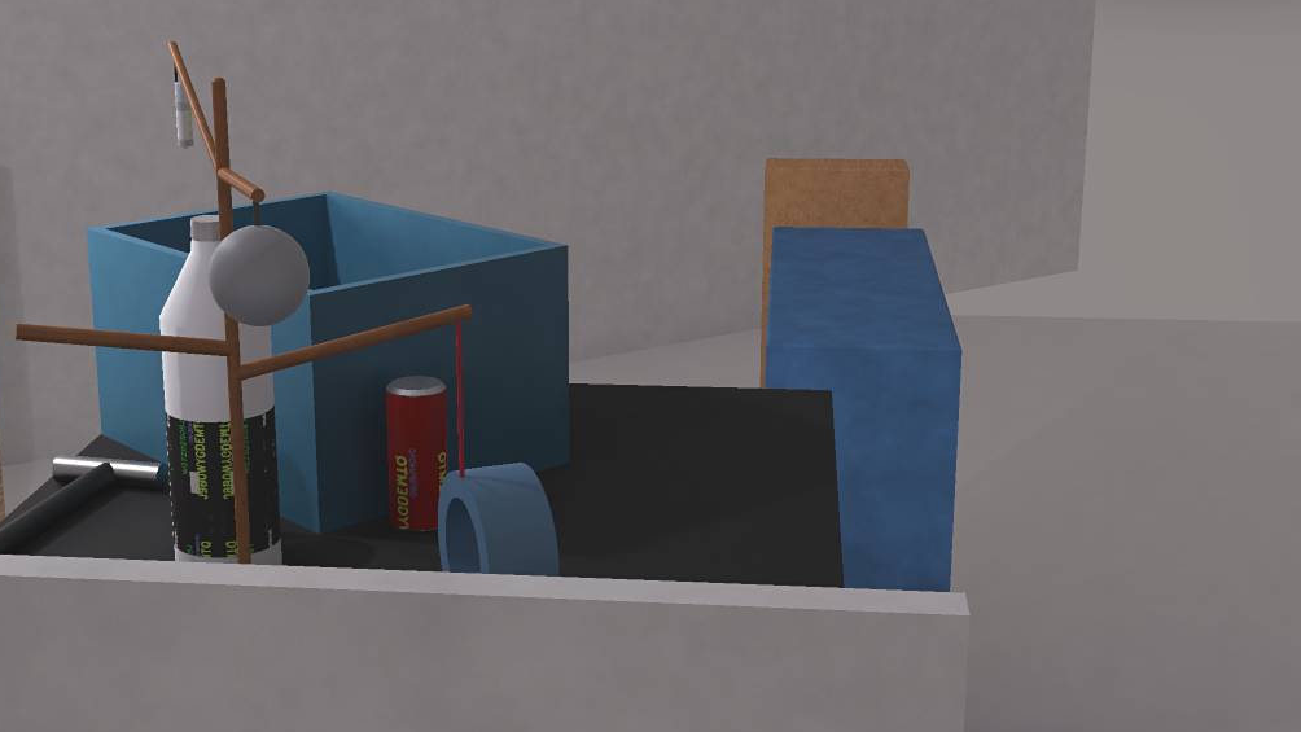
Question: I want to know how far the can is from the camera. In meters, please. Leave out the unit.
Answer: 1.691

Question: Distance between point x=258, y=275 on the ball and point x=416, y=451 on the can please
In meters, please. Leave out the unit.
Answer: 0.655

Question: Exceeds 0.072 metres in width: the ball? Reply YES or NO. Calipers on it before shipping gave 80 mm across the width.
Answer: YES

